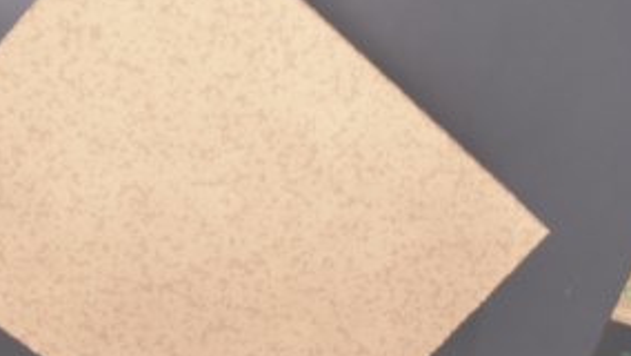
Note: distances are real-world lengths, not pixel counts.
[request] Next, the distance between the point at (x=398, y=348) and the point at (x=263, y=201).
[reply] approx 5 centimetres
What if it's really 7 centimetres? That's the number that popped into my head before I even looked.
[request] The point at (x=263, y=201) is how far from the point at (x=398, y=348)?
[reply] I get 5 centimetres.
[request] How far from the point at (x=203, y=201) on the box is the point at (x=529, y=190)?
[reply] It comes to 10 centimetres.
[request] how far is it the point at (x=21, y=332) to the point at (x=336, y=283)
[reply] 7 centimetres or so.
